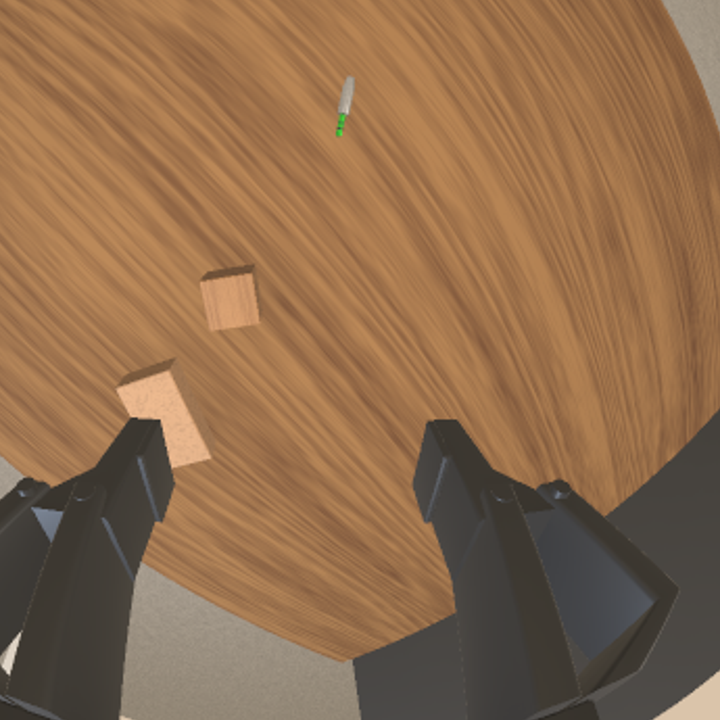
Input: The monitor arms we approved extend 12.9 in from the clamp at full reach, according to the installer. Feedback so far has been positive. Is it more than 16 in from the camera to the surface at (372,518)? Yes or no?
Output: no
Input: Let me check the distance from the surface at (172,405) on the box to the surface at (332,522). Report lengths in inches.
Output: roughly 6.9 in
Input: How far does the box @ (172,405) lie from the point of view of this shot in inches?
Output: roughly 8.9 in
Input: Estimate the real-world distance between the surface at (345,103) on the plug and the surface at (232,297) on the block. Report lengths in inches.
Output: roughly 5 in
